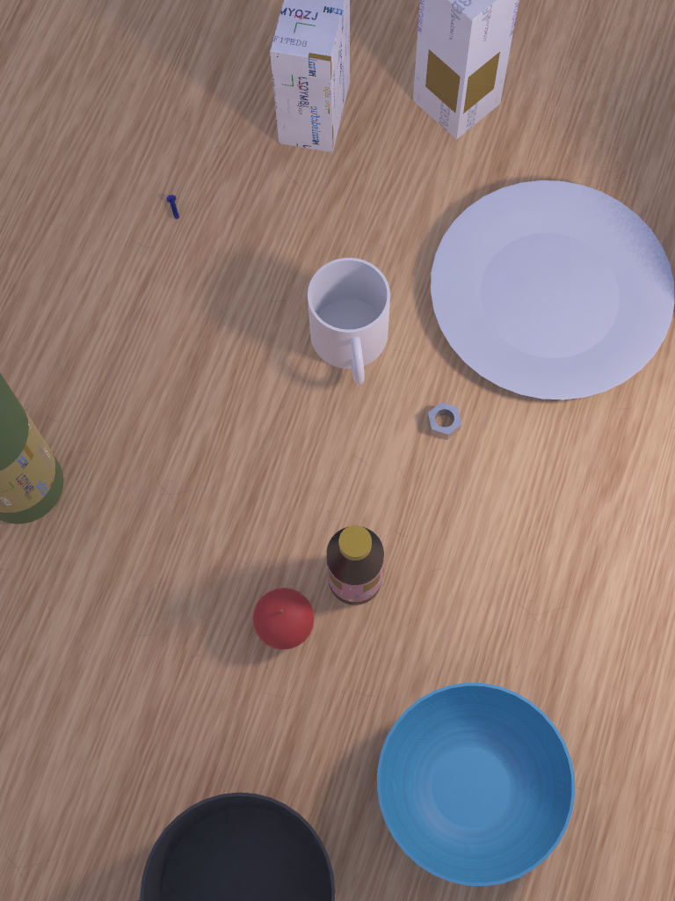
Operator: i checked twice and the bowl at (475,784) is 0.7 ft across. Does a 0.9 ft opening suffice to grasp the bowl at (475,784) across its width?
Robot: yes
